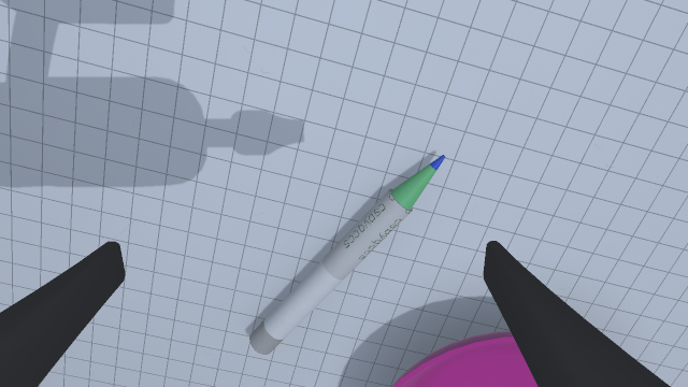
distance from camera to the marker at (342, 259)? Roughly 0.243 meters.
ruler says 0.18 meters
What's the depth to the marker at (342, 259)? 0.18 meters.
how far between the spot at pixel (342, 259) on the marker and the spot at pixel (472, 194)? Roughly 0.054 meters.
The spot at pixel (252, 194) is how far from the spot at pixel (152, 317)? Roughly 0.074 meters.
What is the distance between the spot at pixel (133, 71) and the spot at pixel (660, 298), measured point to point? Roughly 0.219 meters.
